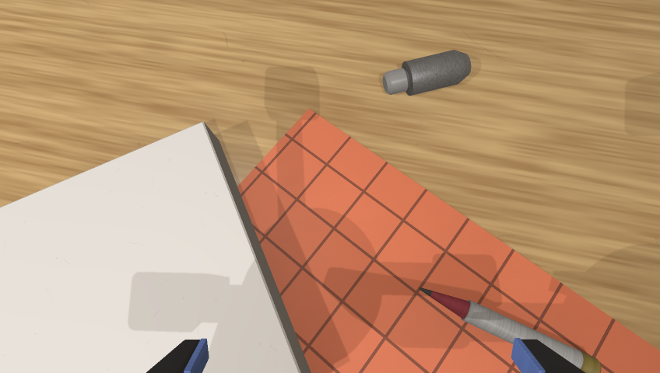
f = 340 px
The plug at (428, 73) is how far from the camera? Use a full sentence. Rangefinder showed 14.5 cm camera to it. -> Seen from the camera, the plug at (428, 73) lies at a depth of 14.5 cm.
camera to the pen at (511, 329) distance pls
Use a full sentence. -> Along the camera's viewing axis, the pen at (511, 329) is 11.7 cm out.
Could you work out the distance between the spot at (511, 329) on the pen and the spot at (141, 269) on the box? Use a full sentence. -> The segment joining the spot at (511, 329) on the pen and the spot at (141, 269) on the box has a length of 13.1 cm.
